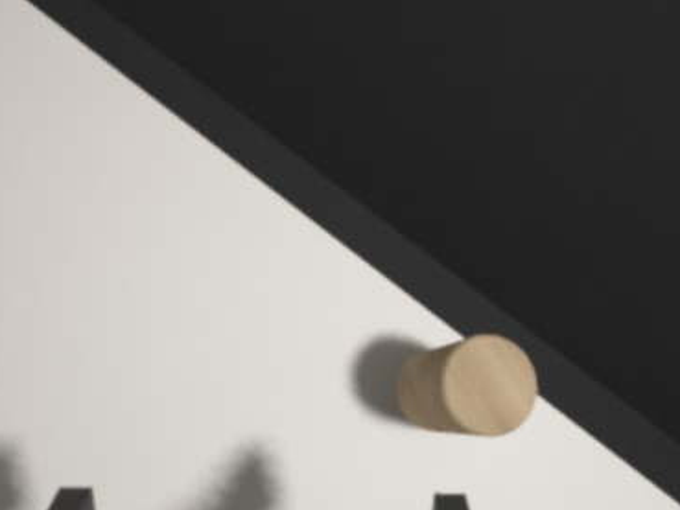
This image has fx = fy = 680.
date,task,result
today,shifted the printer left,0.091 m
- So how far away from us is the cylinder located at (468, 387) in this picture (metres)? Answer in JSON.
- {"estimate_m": 0.189}
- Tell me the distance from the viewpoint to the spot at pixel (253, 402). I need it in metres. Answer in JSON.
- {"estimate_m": 0.228}
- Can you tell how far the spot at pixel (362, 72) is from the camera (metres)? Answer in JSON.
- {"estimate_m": 0.71}
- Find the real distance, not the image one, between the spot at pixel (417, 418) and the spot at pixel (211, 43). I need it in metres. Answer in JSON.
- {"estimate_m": 0.754}
